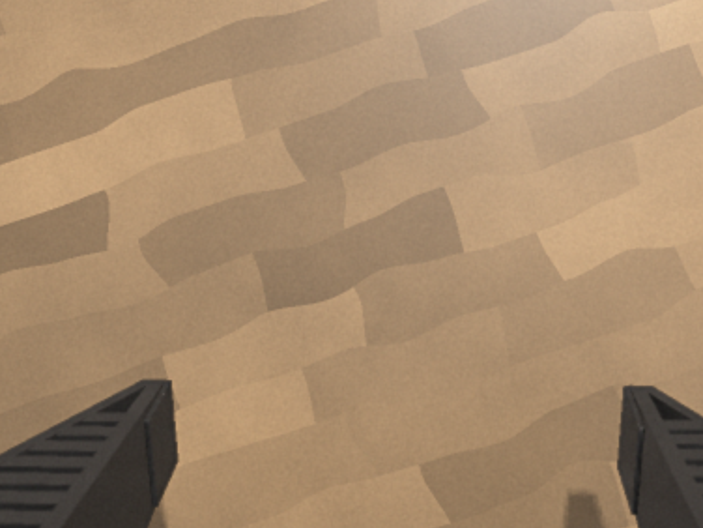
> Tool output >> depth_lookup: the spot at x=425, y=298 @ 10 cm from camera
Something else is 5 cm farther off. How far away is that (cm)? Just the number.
15
